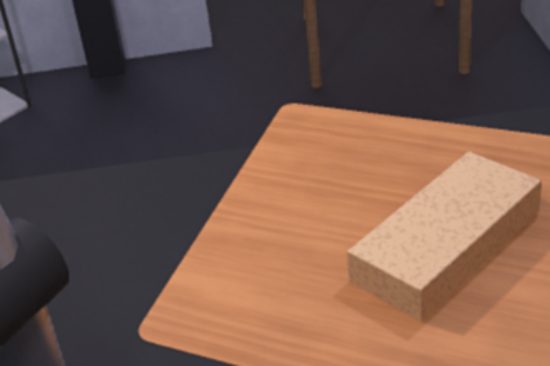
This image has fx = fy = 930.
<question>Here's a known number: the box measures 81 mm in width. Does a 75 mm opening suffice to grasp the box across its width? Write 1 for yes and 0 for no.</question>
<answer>0</answer>
